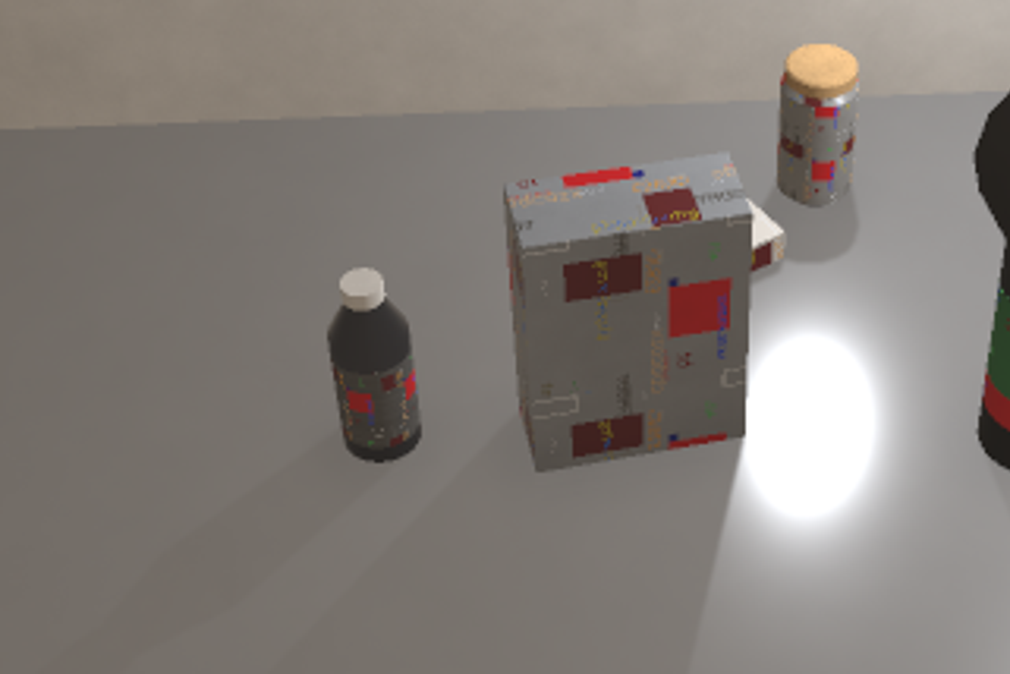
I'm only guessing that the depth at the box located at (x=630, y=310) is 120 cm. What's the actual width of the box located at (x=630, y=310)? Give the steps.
Depth ≈ 142.3 cm
Opposite edges: (514, 329), (748, 295)
Span in the image = √((748 − 514)² + (329 − 295)²) = 236 px
Focal length ≈ 2040 px
Physical span = depth × span in the image ÷ focal length = 142.3 × 236 ÷ 2040 = 16.5 cm
